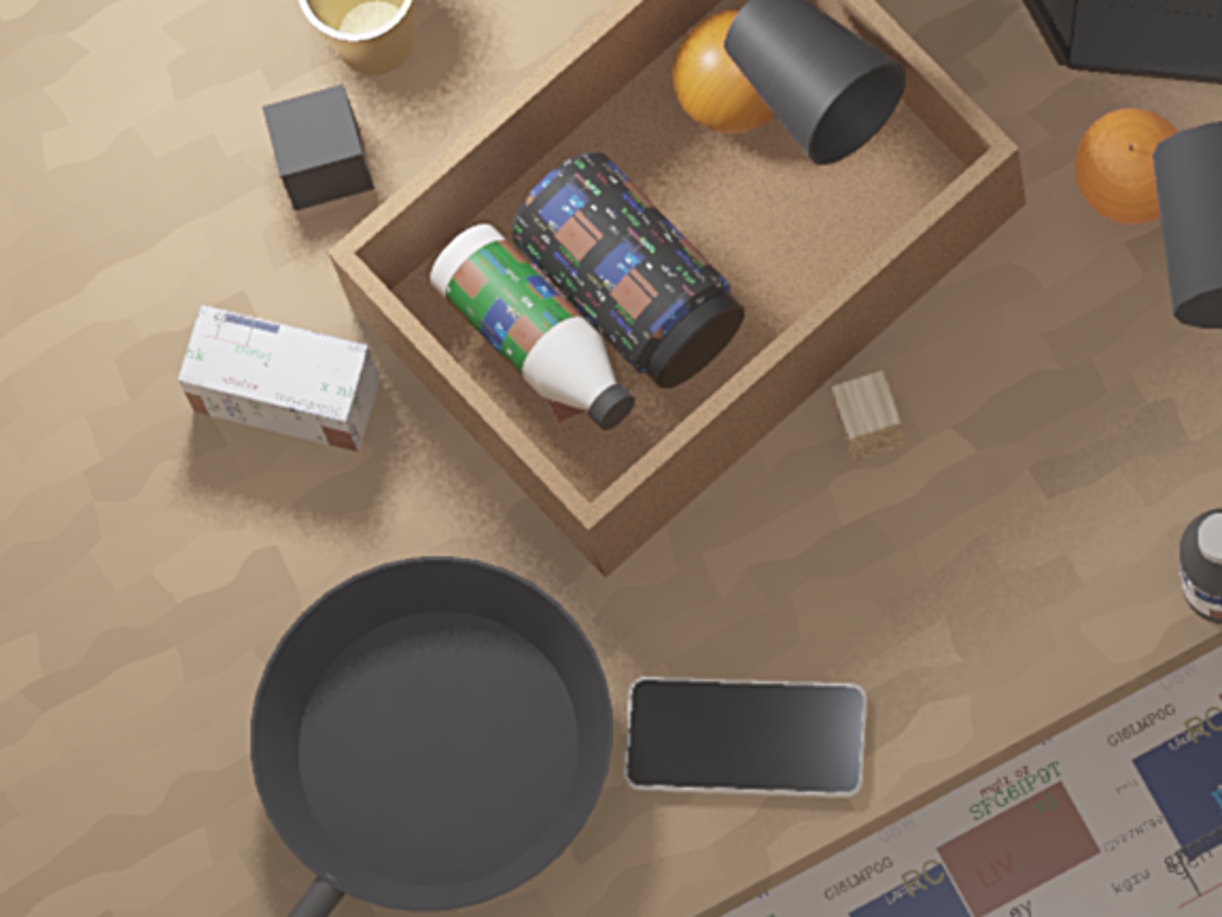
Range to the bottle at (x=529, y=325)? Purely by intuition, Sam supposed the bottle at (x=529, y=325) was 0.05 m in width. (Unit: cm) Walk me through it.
True size ≈ 5.4 cm
Edge pixels: (507, 361), (566, 302)
Size in the image = sqrt((566 - 507)^2 + (361 - 302)^2) = 83 px
Focal length ≈ 8170 px
Distance = focal length * true size / size in the image = 8170 * 5.4 / 83 = 531.5 cm
